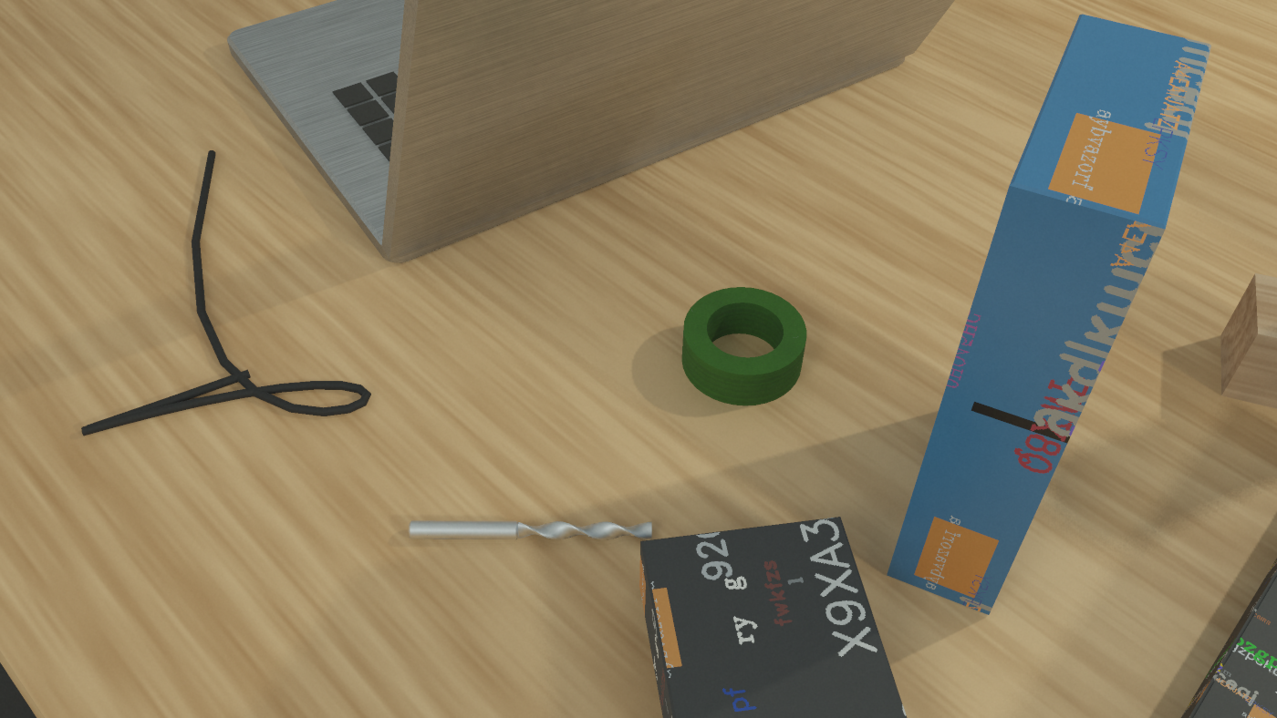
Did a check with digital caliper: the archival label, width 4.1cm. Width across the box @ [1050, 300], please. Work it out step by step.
Depth: about 30.6 cm
Endpoints: (979, 282), (1115, 336)
Apparent span = sqrt((1115 - 979)^2 + (336 - 282)^2) = 146 px
Focal length: about 1140 px
True span = depth * apparent span / focal length = 30.6 * 146 / 1140 = 3.9 cm
